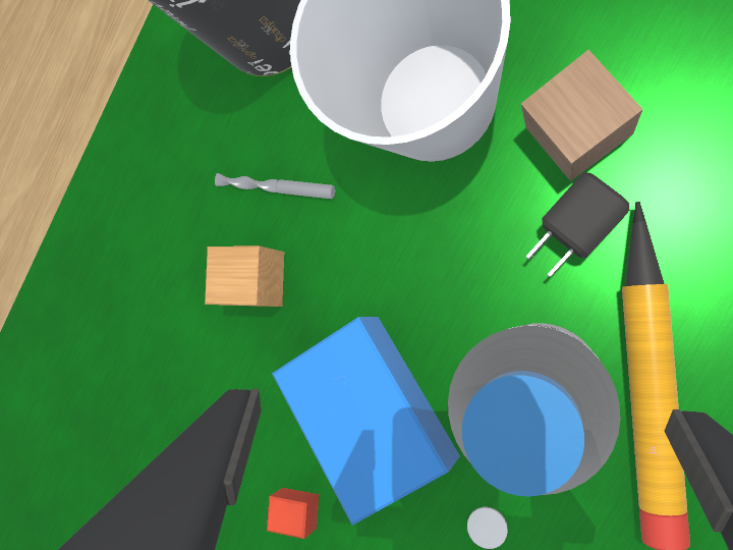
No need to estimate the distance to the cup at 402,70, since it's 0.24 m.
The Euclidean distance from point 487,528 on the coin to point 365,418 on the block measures 0.062 m.
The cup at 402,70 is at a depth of 0.24 m.
